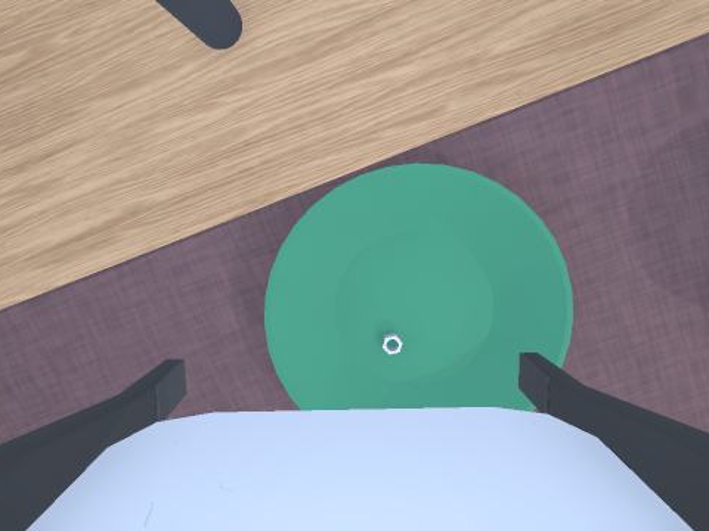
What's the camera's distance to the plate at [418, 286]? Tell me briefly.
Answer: The z-distance from the camera to the plate at [418, 286] is 25.5 cm.
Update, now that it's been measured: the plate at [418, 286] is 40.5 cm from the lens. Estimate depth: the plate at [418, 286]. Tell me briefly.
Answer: The plate at [418, 286] is at a depth of 40.5 cm.
